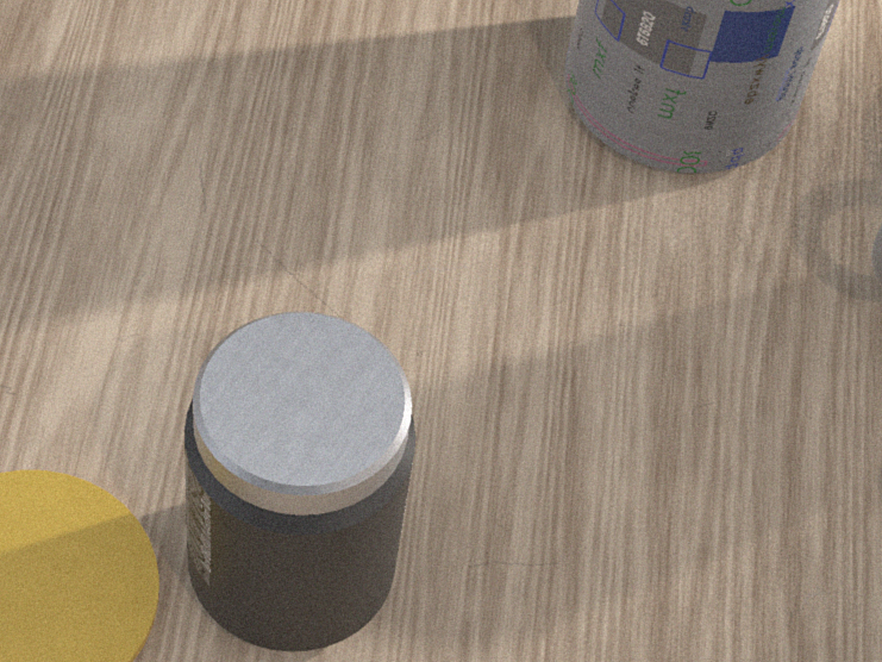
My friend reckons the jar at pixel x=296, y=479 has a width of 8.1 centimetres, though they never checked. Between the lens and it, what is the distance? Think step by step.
Physical size ≈ 6.5 cm
Endpoints: (186, 481), (408, 481)
Size in the image = 408 - 186 = 222 px
Focal length ≈ 1980 px
Depth = focal length * physical size / size in the image = 1980 * 6.5 / 222 = 58.0 cm
